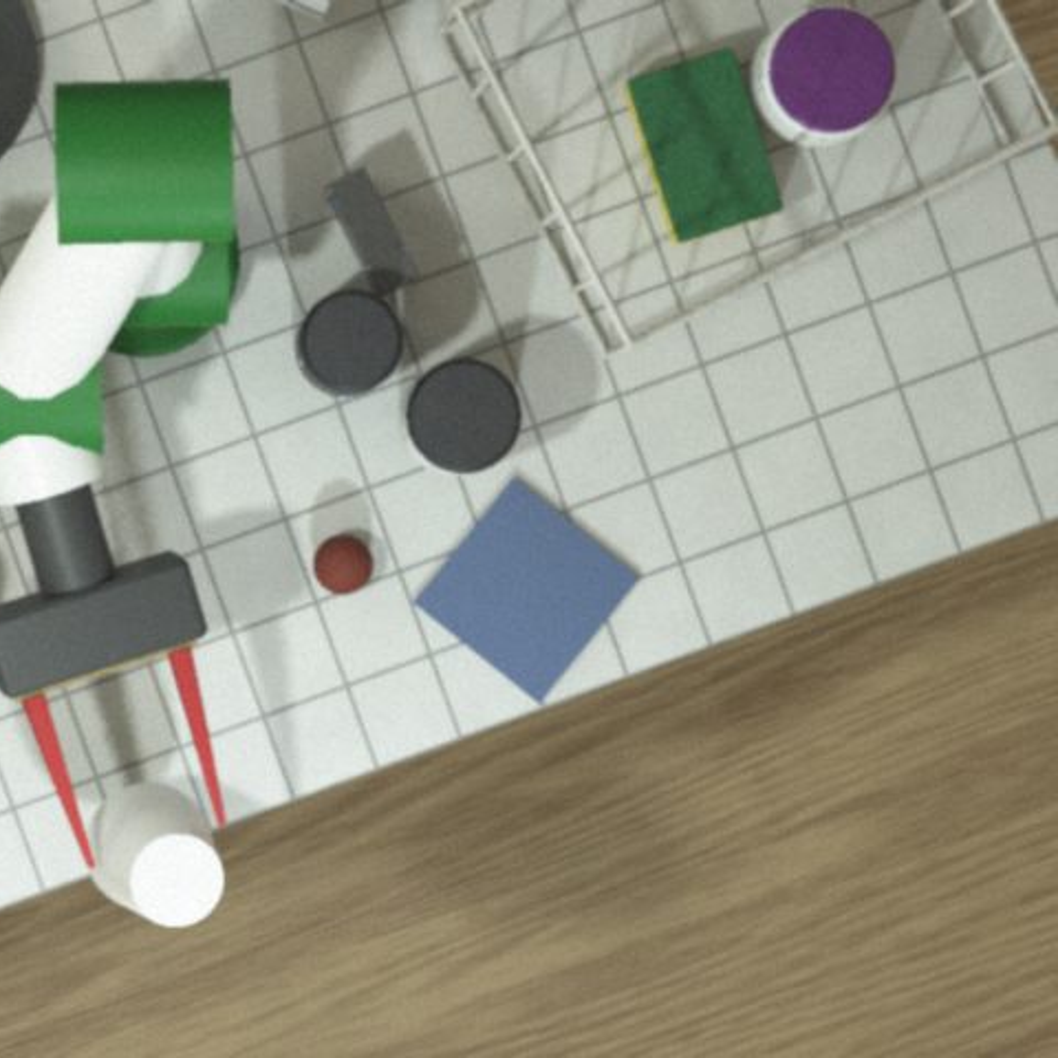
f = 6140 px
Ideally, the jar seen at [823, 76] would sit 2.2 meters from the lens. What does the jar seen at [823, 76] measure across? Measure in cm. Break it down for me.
Depth: about 392.6 cm
Opposite edges: (772, 128), (876, 23)
Apparent size = sqrt((876 - 772)^2 + (128 - 23)^2) = 148 px
True size = depth * apparent size / focal length = 392.6 * 148 / 6140 = 9.5 cm
